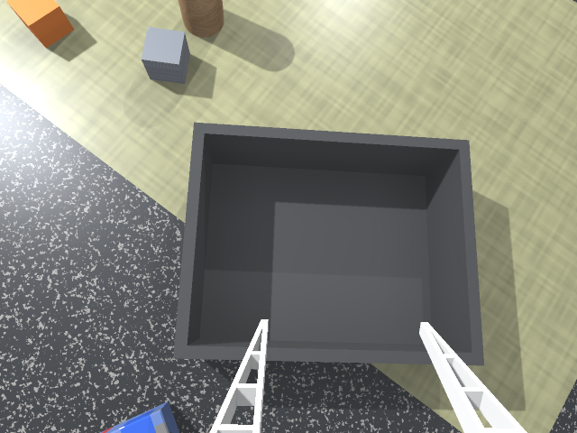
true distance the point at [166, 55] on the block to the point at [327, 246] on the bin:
17 centimeters.
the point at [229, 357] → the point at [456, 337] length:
13.3 centimeters.
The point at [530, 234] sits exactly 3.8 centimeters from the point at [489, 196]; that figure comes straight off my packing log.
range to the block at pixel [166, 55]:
27.2 centimeters.
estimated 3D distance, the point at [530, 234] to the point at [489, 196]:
3.8 centimeters.
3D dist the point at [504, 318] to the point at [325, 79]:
20.7 centimeters.
